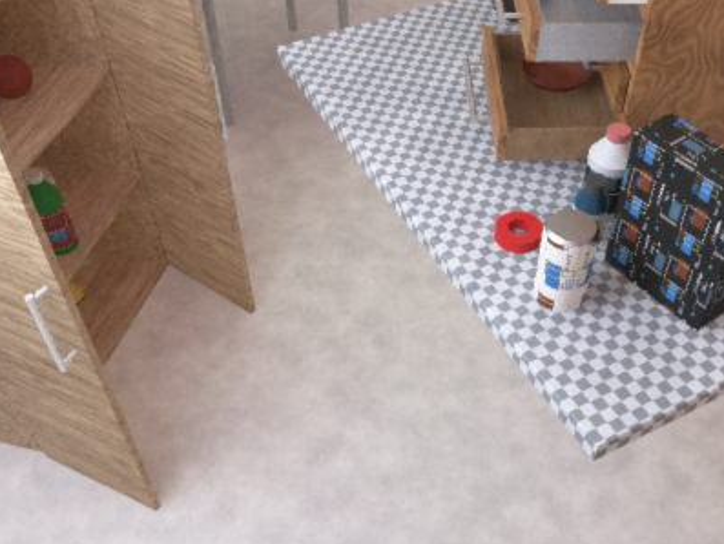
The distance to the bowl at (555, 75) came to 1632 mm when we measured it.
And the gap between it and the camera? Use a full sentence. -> The bowl at (555, 75) is at a depth of 1632 mm.
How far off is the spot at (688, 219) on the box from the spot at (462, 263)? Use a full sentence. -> A string stretched from the spot at (688, 219) on the box to the spot at (462, 263) would measure 347 mm.
